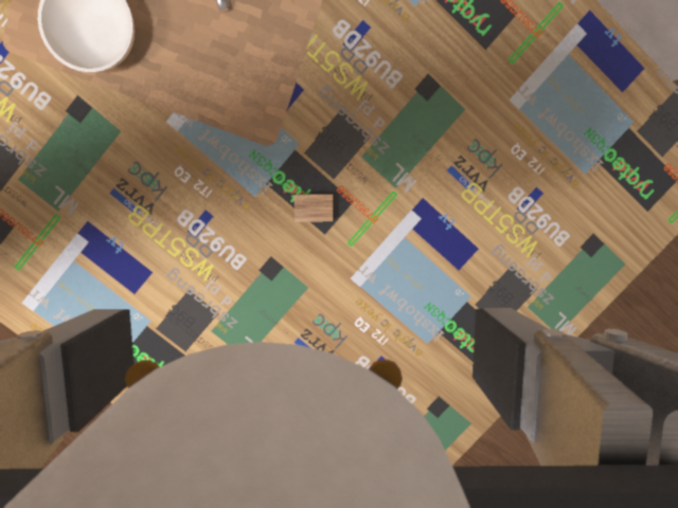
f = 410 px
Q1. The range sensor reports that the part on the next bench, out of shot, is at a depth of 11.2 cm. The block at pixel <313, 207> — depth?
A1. ~42 cm

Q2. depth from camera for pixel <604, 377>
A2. ~7.4 cm

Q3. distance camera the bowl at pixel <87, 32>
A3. ~40.1 cm

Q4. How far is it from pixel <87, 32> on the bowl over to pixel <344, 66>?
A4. ~25.5 cm

